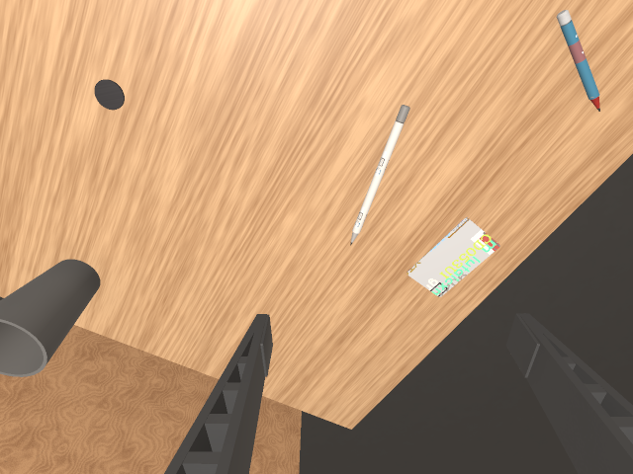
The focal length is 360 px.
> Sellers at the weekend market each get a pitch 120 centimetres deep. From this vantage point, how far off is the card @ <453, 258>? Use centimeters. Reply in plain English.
It's about 37.8 centimetres away.
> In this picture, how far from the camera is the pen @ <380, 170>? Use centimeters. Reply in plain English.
Around 32.5 centimetres.
